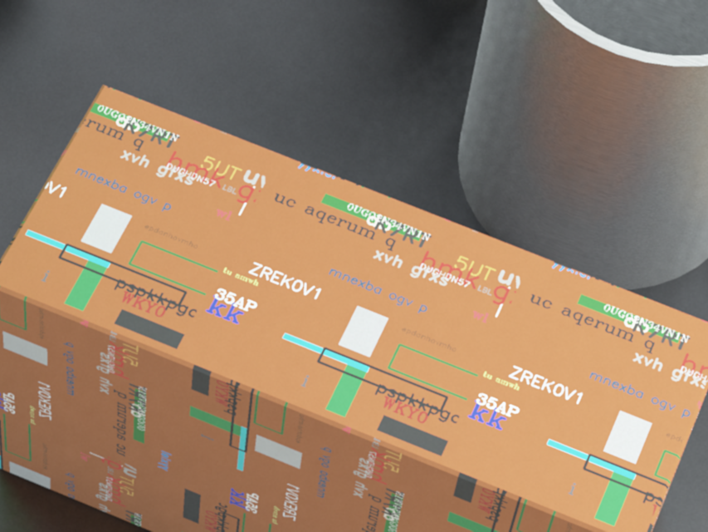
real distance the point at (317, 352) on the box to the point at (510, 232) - 12.9 centimetres
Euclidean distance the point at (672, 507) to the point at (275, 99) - 15.8 centimetres
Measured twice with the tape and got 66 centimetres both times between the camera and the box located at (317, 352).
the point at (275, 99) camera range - 81.7 centimetres
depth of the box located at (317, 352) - 66 centimetres
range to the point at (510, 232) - 78.7 centimetres
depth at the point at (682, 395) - 66.2 centimetres
